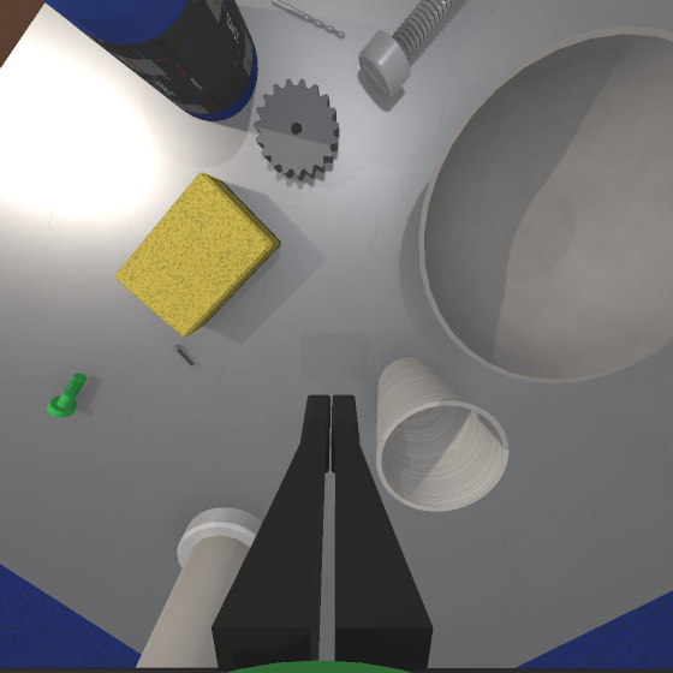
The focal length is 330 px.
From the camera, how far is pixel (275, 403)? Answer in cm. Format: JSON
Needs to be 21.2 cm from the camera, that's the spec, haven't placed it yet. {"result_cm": 28.9}
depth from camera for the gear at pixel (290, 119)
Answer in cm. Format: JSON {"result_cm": 20.6}
